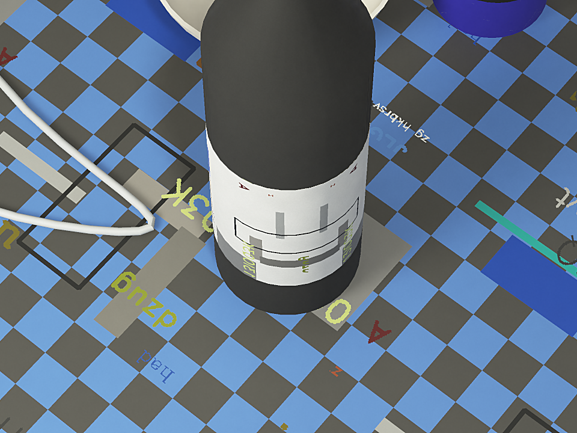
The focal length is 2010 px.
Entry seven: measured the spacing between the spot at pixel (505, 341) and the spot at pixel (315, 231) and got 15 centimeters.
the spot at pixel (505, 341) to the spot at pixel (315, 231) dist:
15 centimeters
